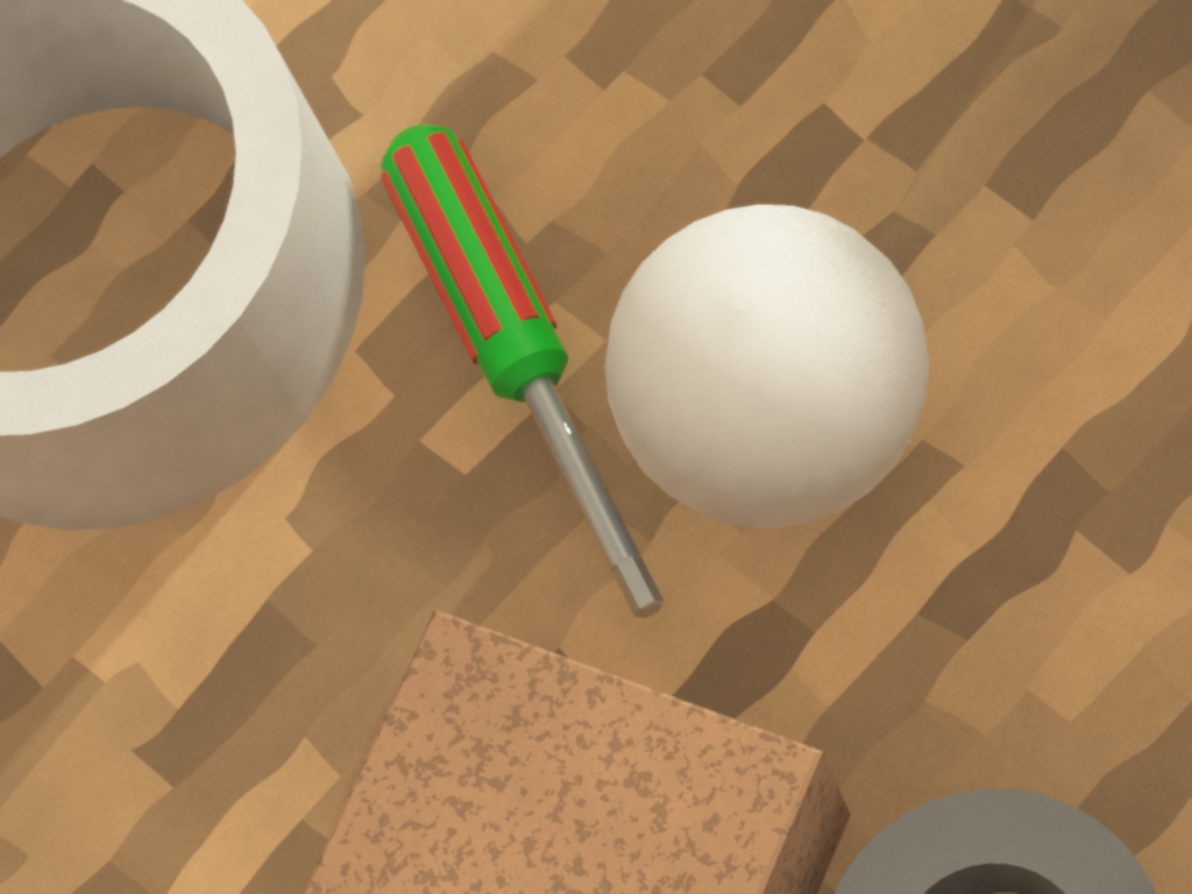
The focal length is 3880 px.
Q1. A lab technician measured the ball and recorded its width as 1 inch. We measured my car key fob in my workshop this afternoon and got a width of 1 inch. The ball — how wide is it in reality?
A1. Width-wise, the ball comes in at 1 inch.

